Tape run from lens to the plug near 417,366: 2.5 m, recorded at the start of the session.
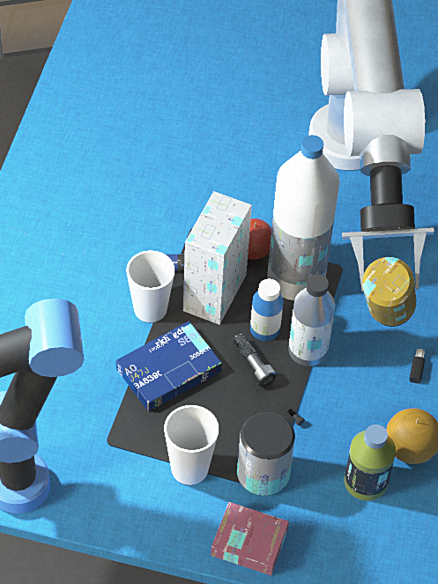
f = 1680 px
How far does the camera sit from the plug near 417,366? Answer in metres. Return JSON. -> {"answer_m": 2.5}
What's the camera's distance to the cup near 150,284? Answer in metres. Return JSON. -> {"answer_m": 2.55}
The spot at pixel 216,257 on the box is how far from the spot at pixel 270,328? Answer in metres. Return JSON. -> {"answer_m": 0.16}
